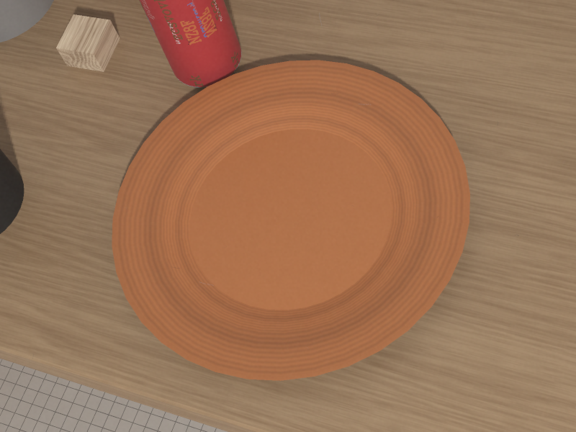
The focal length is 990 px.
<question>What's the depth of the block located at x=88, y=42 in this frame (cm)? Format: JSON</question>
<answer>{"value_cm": 73.4}</answer>
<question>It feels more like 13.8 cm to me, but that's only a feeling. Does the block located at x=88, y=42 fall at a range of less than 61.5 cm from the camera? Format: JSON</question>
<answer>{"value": false}</answer>
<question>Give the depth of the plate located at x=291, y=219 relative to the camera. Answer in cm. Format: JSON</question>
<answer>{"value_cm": 65}</answer>
